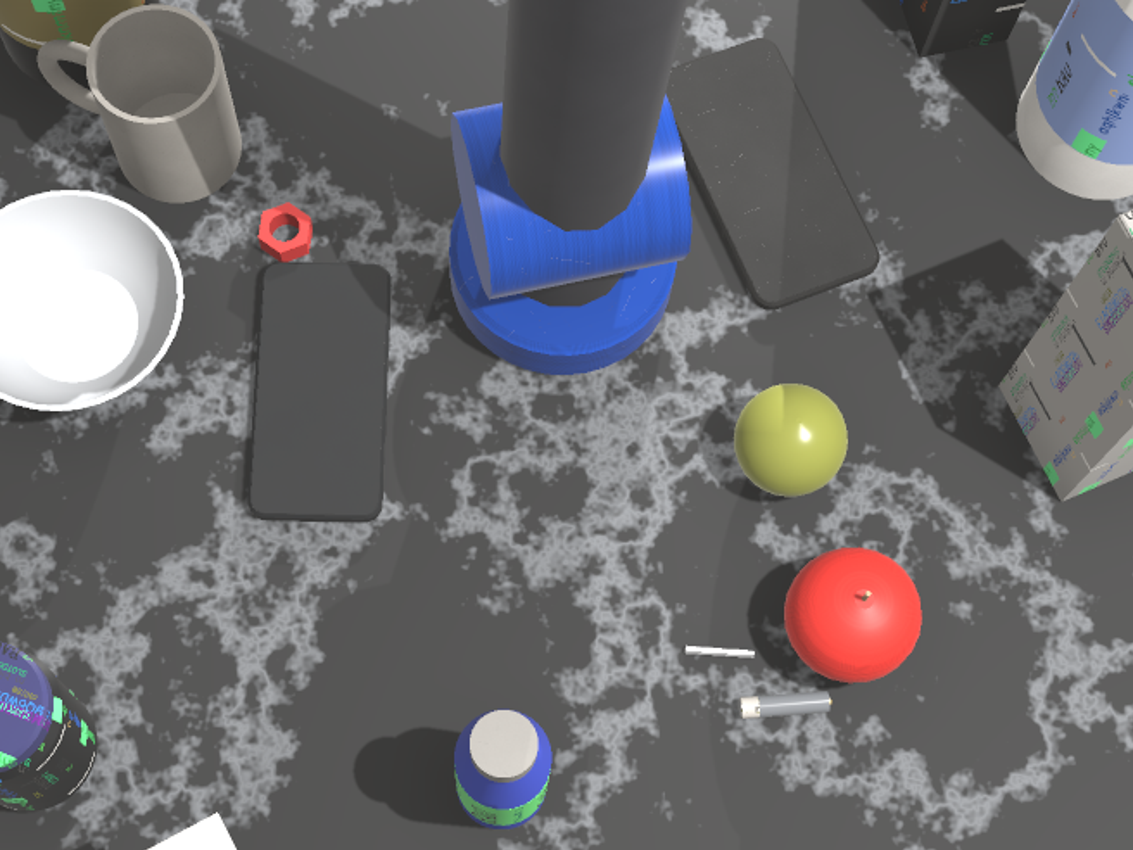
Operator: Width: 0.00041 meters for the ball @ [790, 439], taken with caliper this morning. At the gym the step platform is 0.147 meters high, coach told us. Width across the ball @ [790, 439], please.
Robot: 0.00041 meters can't be right. It looks like about 0.055 meters.
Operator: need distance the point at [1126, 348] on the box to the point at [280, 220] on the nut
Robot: ~0.438 meters
